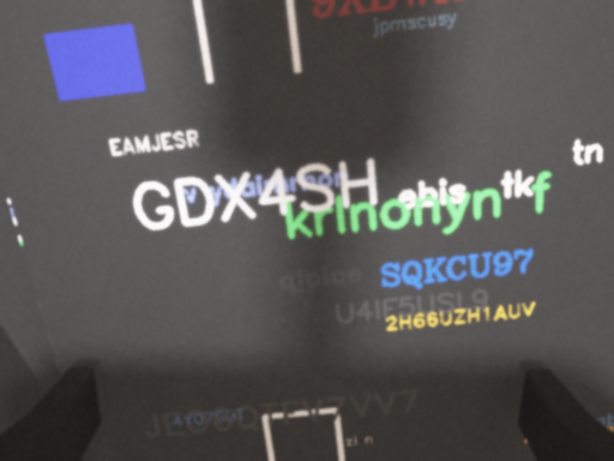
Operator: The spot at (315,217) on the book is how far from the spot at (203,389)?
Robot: approx. 56mm
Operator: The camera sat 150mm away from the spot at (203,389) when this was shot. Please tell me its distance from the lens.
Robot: 150mm
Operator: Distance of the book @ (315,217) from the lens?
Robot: approx. 135mm
